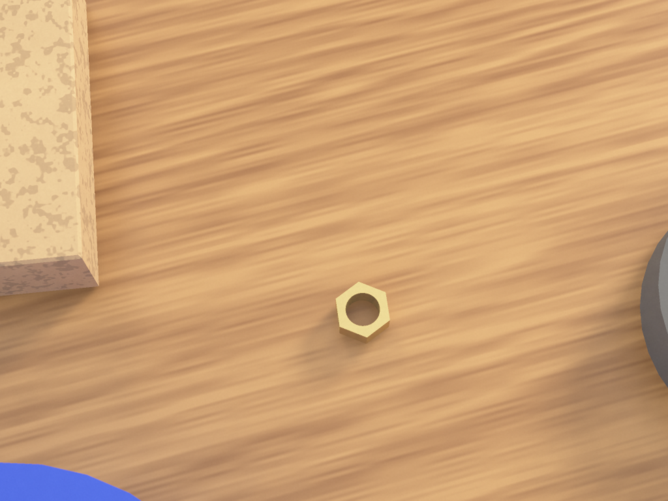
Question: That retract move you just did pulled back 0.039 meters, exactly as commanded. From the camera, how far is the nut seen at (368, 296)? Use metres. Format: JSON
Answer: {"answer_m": 0.316}

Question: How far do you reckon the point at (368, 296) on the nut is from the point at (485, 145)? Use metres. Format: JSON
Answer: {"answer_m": 0.055}

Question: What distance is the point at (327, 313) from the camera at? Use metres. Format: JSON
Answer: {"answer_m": 0.319}

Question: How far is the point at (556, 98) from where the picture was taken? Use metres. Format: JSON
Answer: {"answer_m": 0.339}

